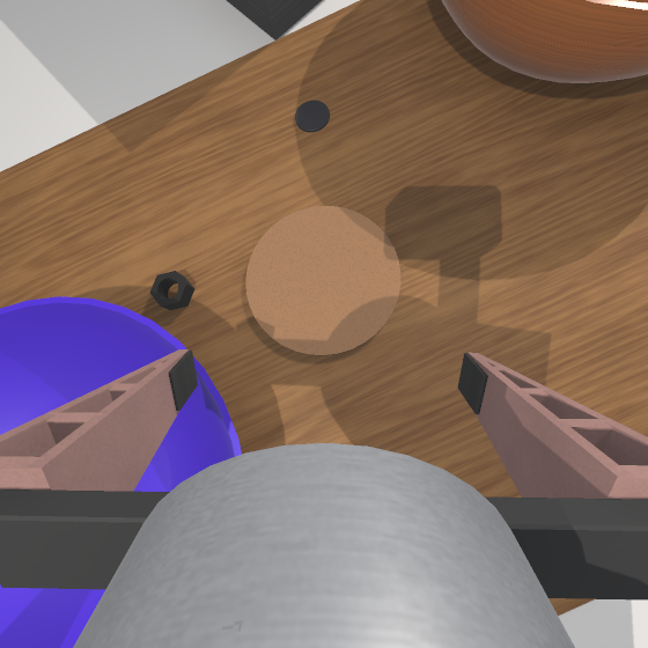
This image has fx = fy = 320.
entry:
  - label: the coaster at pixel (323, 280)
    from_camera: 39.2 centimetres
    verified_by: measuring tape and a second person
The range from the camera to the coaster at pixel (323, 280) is 39.2 centimetres.
